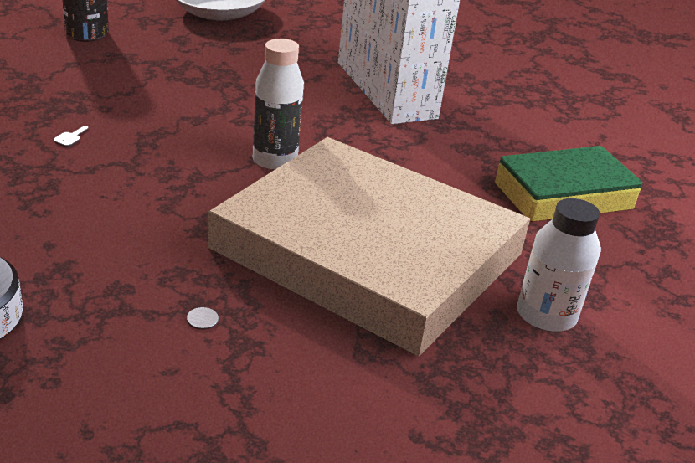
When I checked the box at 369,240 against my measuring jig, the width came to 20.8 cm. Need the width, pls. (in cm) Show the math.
Actual size ~ 20.8 cm (as stated)
So the width is 20.8 cm.
